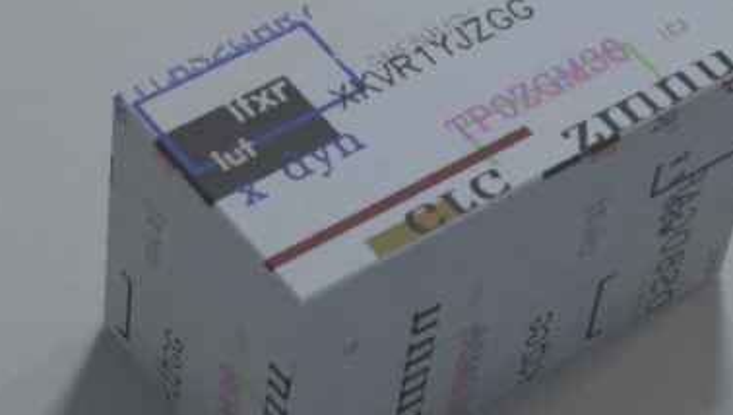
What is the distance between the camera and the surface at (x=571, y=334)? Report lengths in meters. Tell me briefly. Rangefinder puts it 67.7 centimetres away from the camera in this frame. It's 0.677m, as stated.
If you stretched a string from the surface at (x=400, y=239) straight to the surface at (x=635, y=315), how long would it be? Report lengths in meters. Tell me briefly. It comes to 0.103m.
